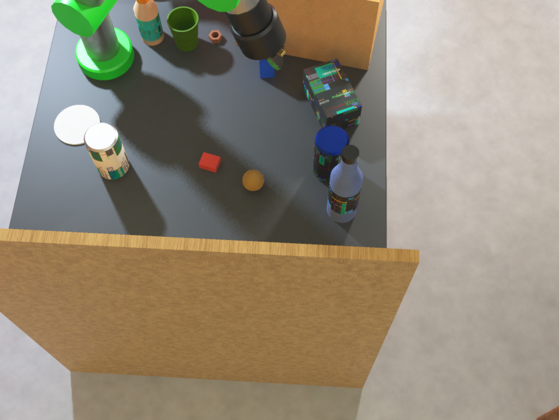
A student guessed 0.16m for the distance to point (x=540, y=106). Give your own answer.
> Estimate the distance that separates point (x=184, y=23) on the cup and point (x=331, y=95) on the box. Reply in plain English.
The distance from point (x=184, y=23) on the cup to point (x=331, y=95) on the box is 0.38m.
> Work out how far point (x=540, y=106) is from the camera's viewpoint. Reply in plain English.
The depth of point (x=540, y=106) is 2.29m.
